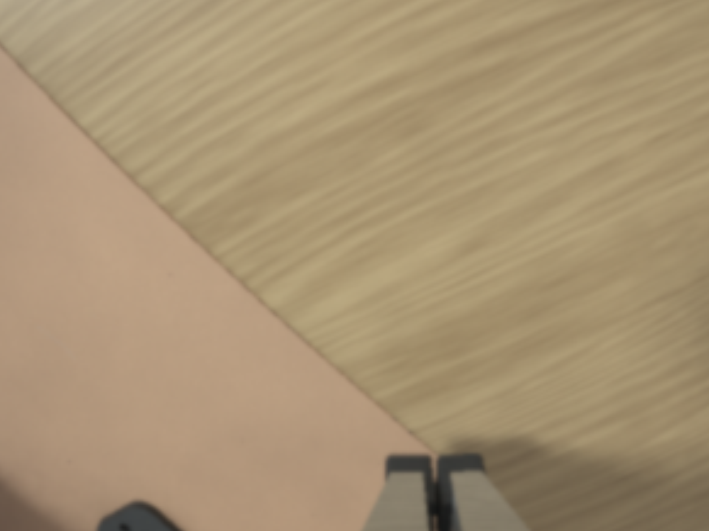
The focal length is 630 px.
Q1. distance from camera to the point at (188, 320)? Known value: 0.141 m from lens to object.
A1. From what you told me, 0.141 m.

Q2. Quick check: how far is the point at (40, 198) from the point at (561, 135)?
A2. It comes to 0.116 m.

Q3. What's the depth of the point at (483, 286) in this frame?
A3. The camera is 0.135 m from the point at (483, 286).

